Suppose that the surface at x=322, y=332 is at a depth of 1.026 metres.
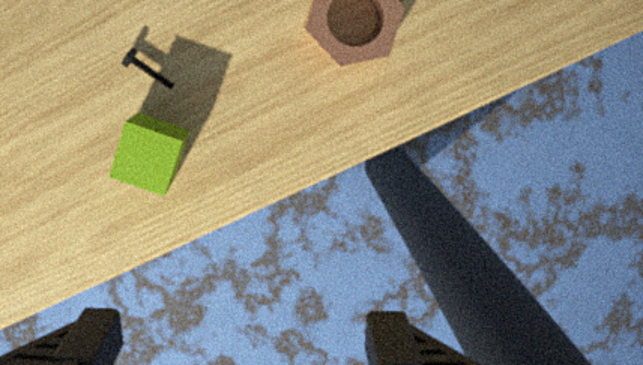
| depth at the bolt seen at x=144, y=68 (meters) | 0.211 |
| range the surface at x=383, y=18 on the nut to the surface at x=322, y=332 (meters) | 0.879 |
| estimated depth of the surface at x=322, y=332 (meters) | 1.026 |
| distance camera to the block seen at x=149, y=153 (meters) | 0.204 |
